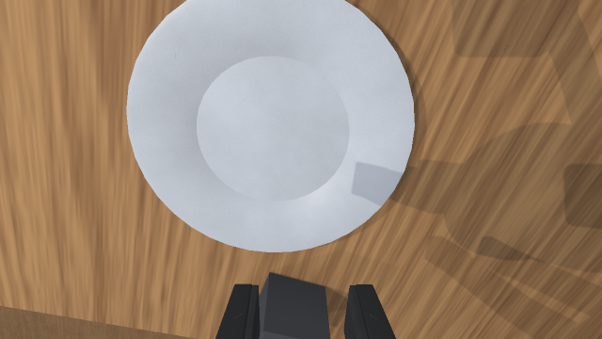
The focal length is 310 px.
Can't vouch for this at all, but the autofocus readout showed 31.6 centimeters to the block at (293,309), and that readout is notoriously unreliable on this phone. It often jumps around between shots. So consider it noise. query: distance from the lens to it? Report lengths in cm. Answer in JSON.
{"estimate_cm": 22.9}
